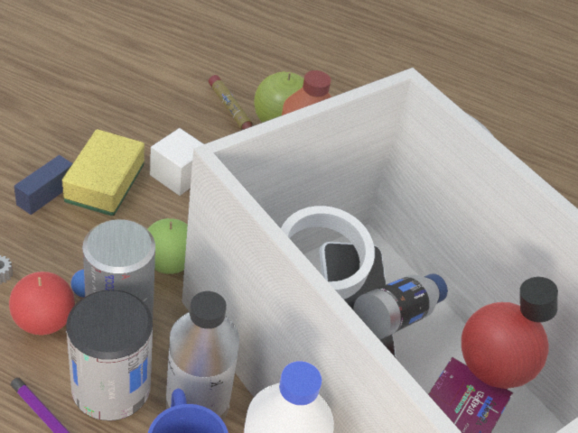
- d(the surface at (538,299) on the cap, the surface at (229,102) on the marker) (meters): 0.53
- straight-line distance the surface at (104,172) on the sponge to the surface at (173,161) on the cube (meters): 0.08
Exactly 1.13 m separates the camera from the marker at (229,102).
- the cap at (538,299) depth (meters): 0.75
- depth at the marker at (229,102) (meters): 1.13
